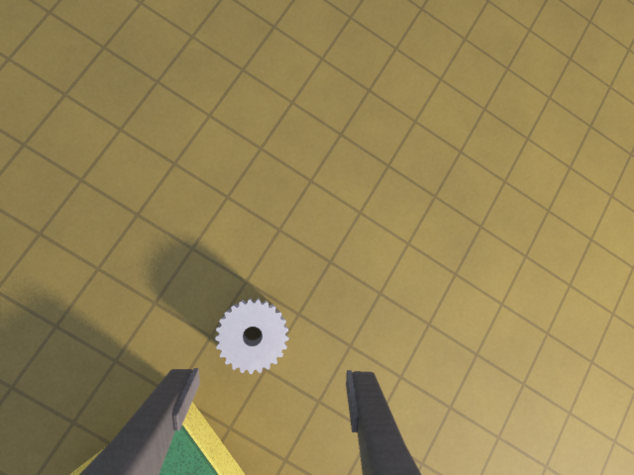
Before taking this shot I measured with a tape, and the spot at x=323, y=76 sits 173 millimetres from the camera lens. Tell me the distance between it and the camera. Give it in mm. 173
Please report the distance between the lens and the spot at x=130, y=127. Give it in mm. 158
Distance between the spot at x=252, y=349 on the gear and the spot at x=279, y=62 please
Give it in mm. 123
